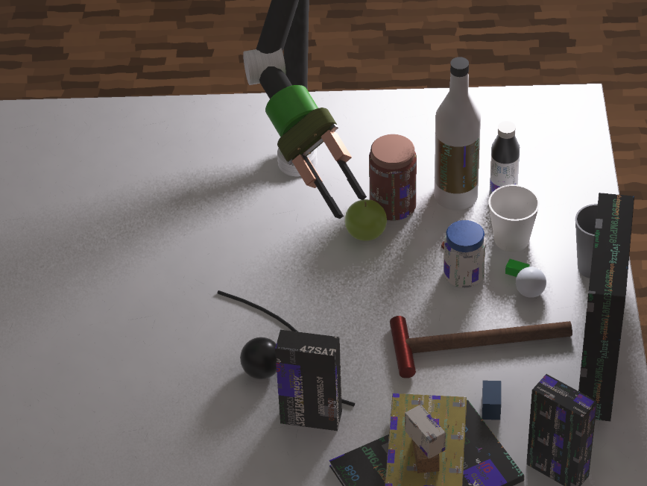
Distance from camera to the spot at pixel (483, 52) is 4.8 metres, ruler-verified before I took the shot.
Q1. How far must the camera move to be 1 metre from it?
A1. 3.8 metres

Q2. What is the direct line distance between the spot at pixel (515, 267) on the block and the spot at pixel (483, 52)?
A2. roughly 1.59 metres

